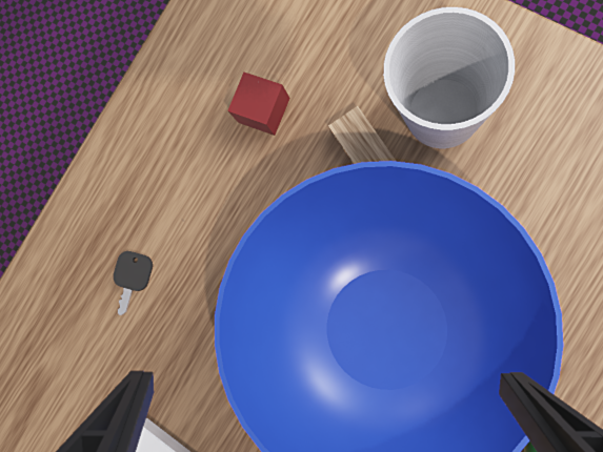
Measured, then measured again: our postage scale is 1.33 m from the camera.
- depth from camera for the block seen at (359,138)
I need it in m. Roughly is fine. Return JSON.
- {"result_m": 0.48}
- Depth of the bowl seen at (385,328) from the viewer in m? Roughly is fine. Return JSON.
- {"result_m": 0.47}
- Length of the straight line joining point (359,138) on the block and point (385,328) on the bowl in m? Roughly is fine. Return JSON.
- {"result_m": 0.13}
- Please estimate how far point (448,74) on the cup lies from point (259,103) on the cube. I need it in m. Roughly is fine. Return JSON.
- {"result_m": 0.13}
